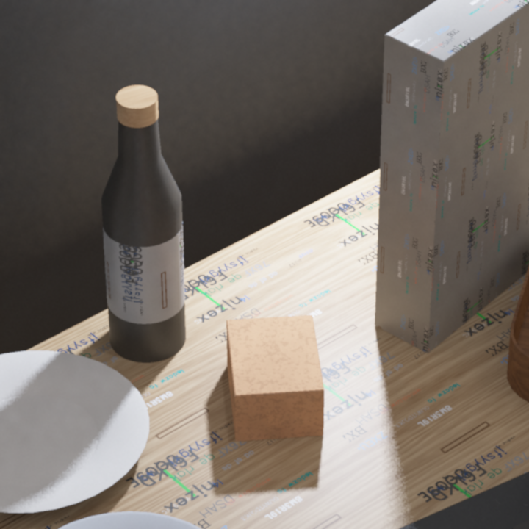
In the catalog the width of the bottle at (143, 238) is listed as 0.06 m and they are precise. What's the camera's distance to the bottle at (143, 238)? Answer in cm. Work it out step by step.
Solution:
True size ~ 6.0 cm (as stated)
Edge pixels: (103, 226), (182, 221)
Size in the image = sqrt((182 - 103)**2 + (226 - 221)**2) = 79 px
Focal length ~ 2280 px
Depth = focal length * true size / size in the image = 2280 * 6.0 / 79 = 173.2 cm
